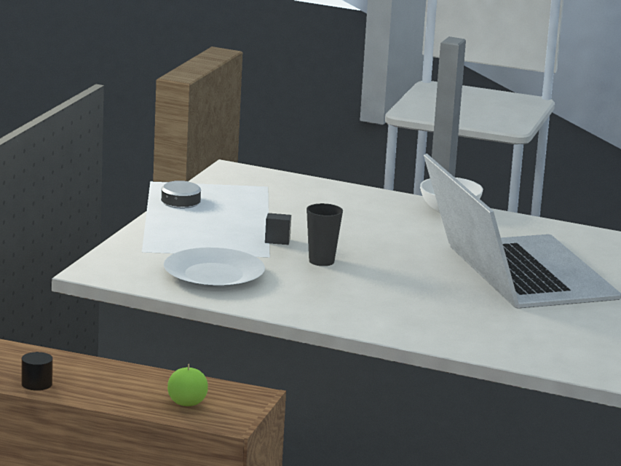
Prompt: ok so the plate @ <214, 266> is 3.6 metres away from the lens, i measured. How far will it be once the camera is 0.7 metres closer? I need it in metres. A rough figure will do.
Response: Going by the figure you gave, it's 2.9 metres.

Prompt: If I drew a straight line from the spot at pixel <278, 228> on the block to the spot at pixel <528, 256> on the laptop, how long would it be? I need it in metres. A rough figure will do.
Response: The vector from the spot at pixel <278, 228> on the block to the spot at pixel <528, 256> on the laptop has a length of 0.4 metres.

